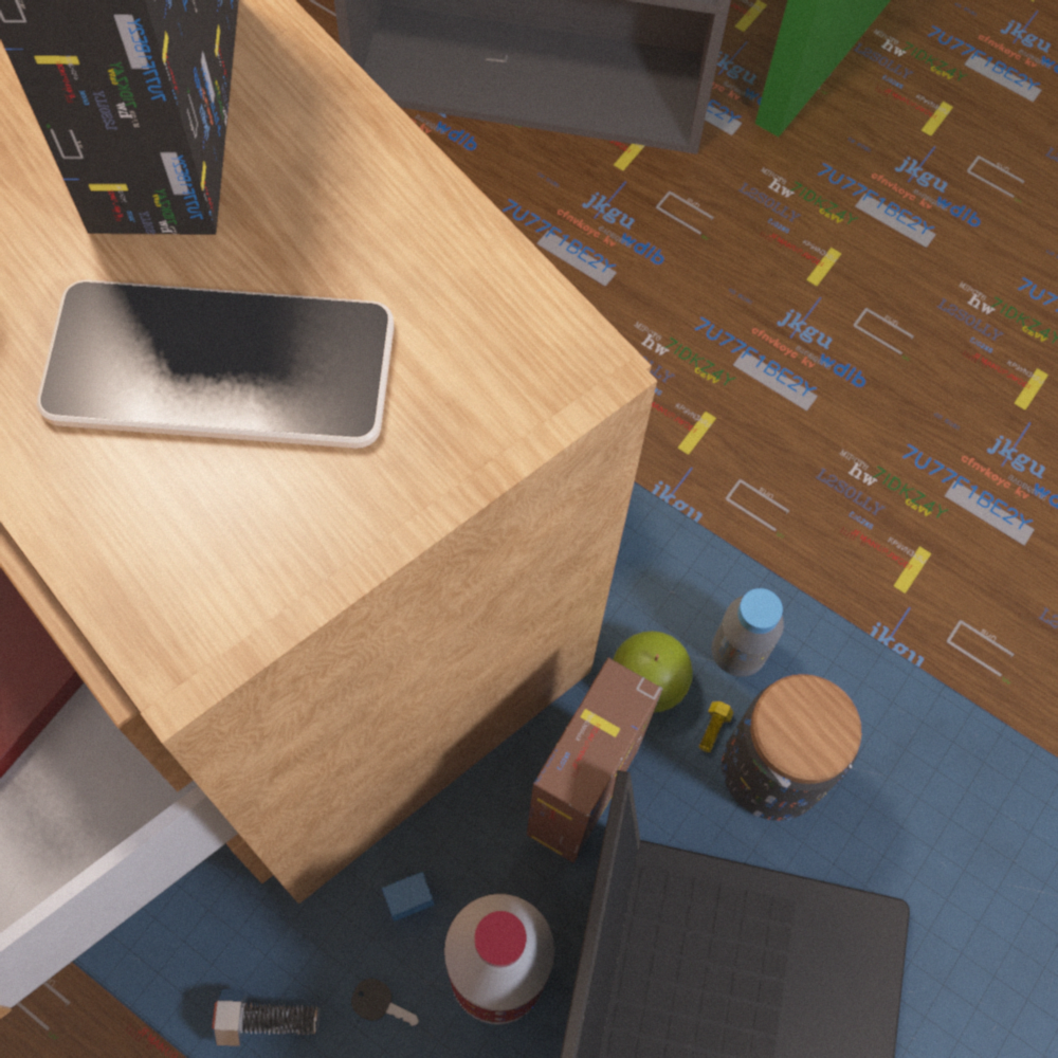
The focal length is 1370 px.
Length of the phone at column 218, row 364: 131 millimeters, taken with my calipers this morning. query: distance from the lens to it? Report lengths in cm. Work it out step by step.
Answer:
Physical size: about 13.1 cm (your figure)
Edges: (49, 351), (387, 376)
Apparent size = sqrt((387 - 49)^2 + (376 - 351)^2) = 339 px
Distance from the camera = focal length * physical size / apparent size = 1370 * 13.1 / 339 = 52.9 cm
